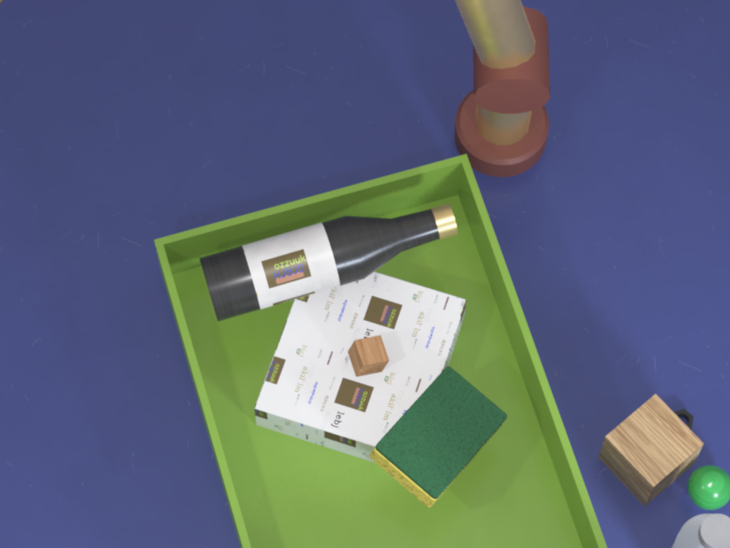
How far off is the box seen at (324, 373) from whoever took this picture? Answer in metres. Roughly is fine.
The box seen at (324, 373) sits about 1.9 metres away.
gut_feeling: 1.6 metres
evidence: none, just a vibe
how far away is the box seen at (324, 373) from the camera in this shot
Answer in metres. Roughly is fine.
Roughly 1.9 metres from the viewpoint.
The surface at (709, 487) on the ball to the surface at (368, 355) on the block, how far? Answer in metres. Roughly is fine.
Looks like 0.3 metres.
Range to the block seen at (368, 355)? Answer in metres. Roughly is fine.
I'd estimate 1.9 metres.
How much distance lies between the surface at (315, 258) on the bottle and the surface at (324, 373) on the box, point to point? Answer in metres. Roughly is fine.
Looks like 0.1 metres.
